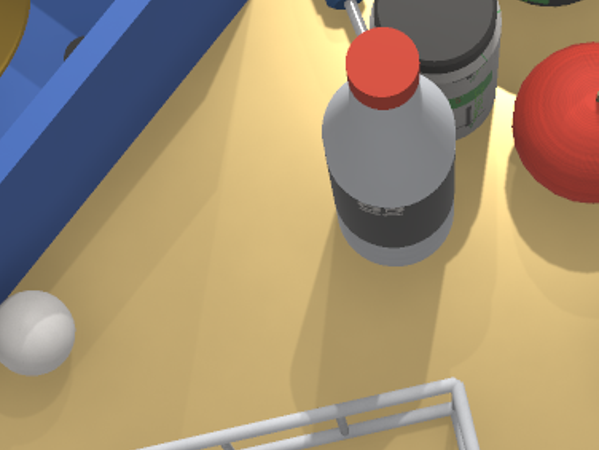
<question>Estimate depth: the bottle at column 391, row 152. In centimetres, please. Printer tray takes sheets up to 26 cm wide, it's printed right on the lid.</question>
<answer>Its depth is about 87.2 cm.</answer>
